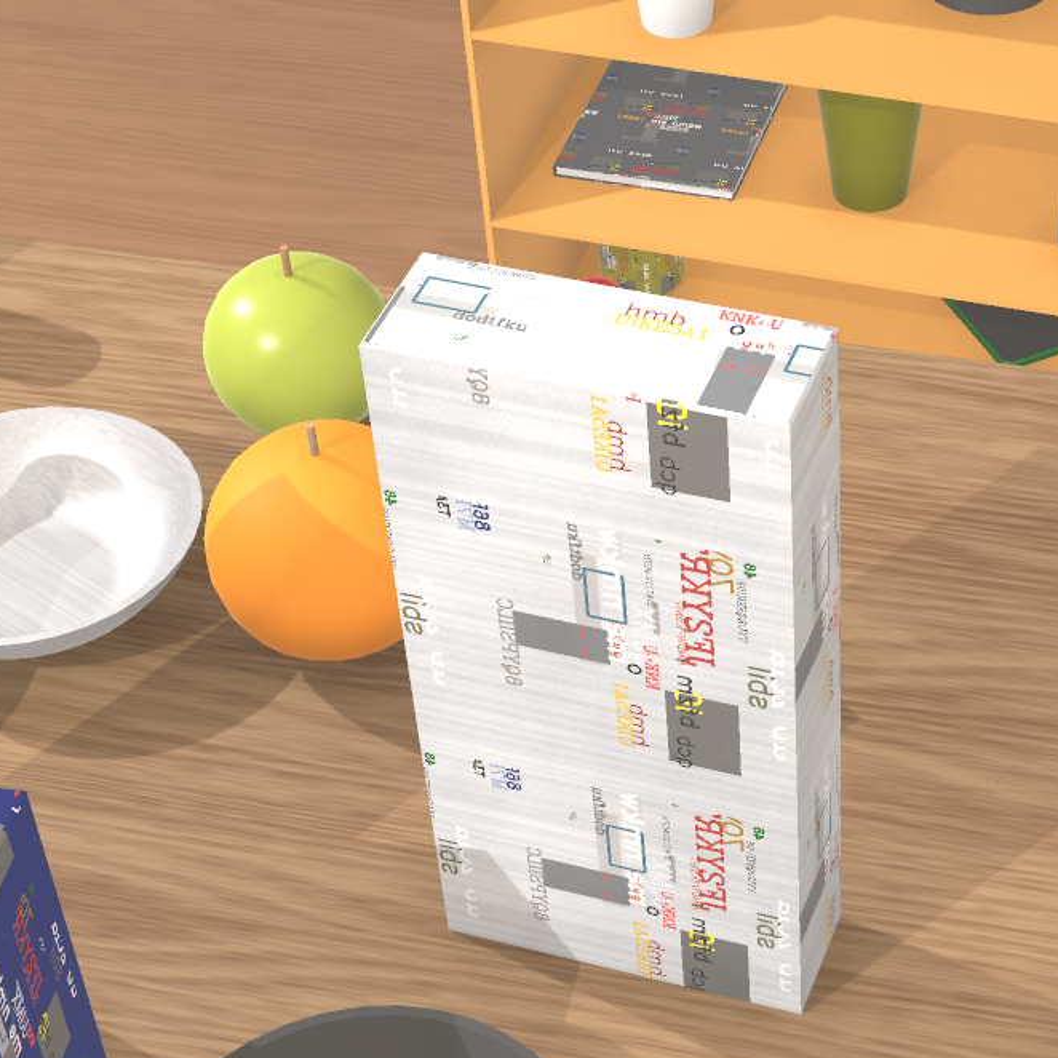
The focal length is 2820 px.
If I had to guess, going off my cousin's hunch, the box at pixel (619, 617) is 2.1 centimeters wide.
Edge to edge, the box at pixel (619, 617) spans 10.4 centimeters.
